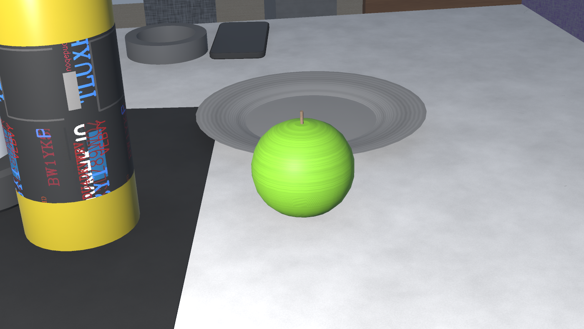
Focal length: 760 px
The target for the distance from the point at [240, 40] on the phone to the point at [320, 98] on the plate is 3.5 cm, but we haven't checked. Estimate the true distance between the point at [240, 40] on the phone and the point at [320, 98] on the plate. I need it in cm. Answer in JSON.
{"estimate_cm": 23.3}
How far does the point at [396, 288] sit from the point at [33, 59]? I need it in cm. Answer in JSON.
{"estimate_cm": 28.1}
